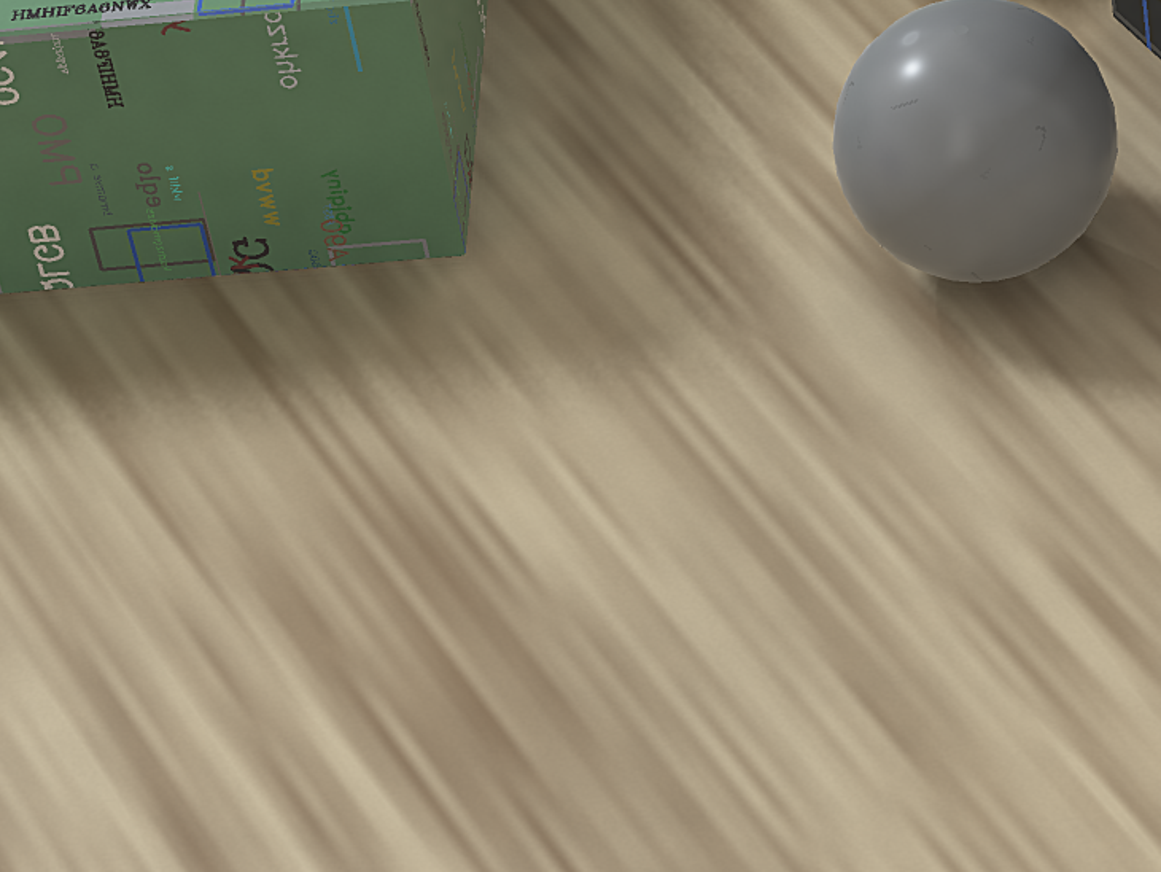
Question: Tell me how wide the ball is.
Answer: 42 mm

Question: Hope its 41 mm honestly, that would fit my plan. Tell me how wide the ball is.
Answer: My estimate is 42 mm.

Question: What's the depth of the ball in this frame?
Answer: I'd say 765 mm.

